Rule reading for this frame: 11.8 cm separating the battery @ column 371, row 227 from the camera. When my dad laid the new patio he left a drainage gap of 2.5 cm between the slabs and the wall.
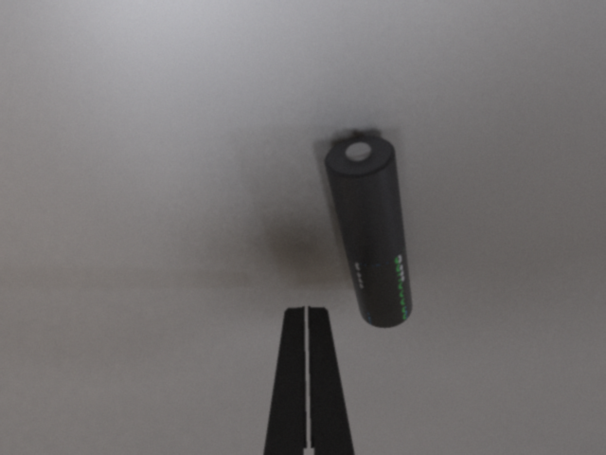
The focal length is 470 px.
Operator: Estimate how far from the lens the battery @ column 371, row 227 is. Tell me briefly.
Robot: The camera is separated from the battery @ column 371, row 227 by 11.8 cm.
